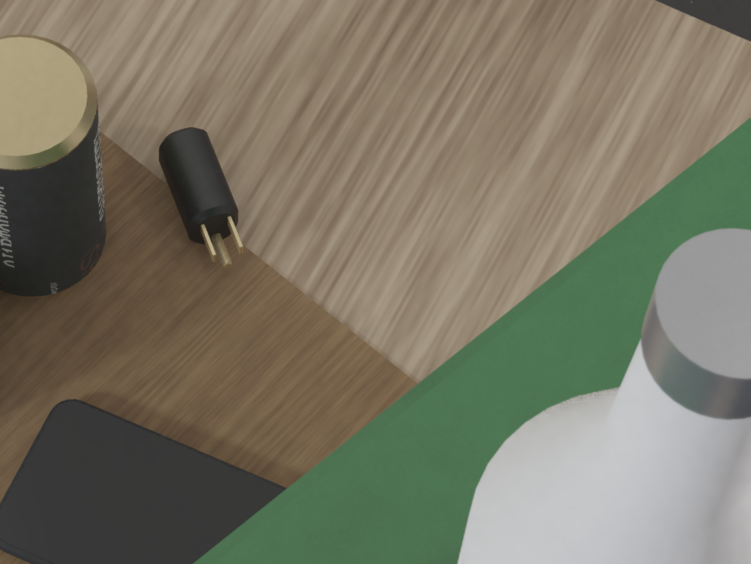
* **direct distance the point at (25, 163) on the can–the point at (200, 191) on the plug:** 4.8 inches
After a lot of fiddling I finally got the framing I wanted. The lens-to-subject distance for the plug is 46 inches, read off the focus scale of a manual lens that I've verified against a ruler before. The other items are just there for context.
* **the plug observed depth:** 46 inches
